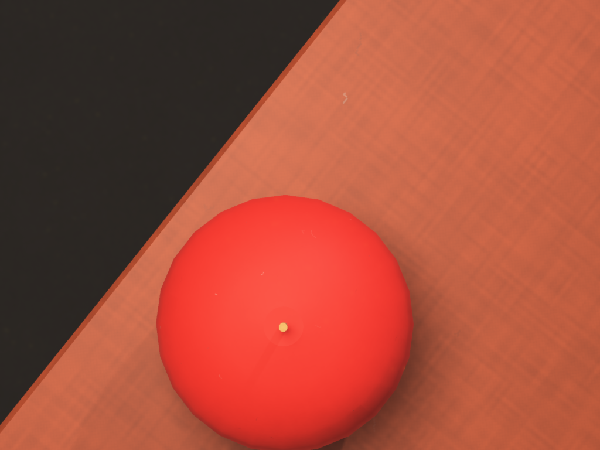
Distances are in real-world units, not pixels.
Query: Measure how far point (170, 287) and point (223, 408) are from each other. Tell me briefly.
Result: About 1.6 inches, straight-line.
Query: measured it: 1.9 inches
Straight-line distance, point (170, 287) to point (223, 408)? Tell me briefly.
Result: Straight line: 1.9 inches.
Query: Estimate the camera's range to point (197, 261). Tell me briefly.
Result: Depth: 21.4 inches.
